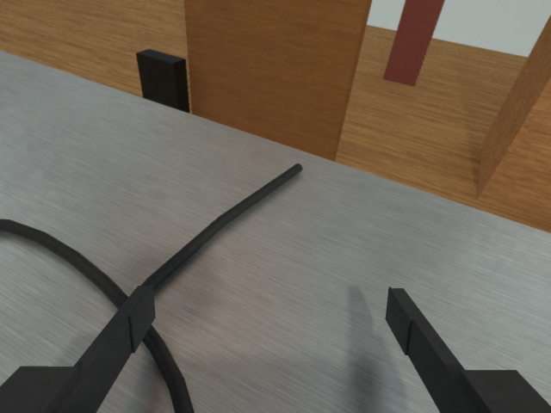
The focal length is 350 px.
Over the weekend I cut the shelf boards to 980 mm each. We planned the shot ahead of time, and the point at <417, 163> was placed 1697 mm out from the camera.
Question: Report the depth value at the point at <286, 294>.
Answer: It's 170 mm away.

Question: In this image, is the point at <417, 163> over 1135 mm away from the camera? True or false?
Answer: true

